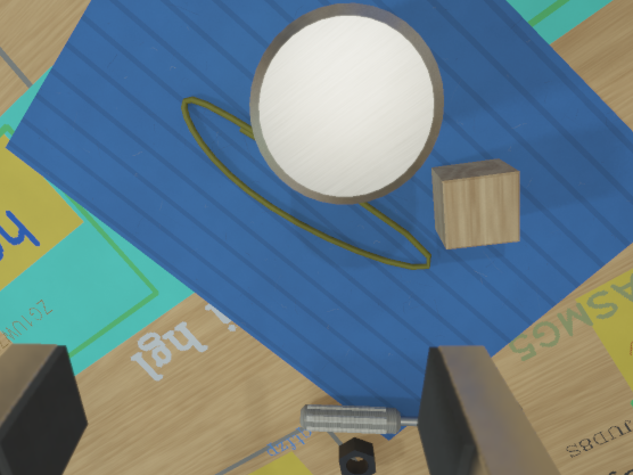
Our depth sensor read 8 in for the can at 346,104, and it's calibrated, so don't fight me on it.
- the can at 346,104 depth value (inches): 8
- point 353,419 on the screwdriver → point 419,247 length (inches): 6
